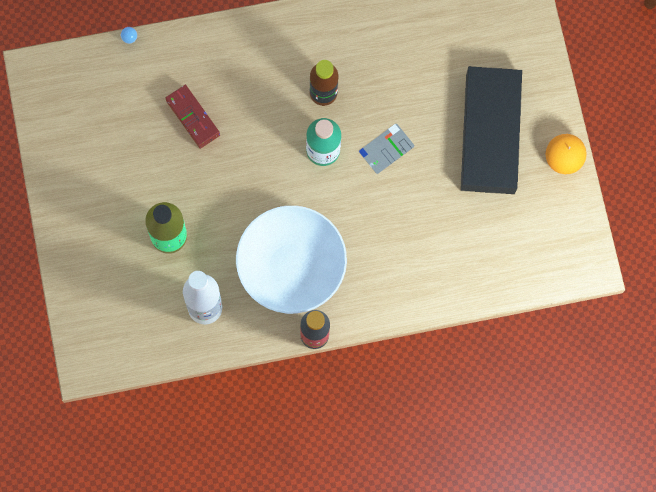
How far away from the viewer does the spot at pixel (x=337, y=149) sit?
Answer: 3.08 metres
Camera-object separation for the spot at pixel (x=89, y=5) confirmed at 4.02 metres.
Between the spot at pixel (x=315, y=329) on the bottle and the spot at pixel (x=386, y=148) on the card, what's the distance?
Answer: 0.4 metres
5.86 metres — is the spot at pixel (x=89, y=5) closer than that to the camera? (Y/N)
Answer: Y
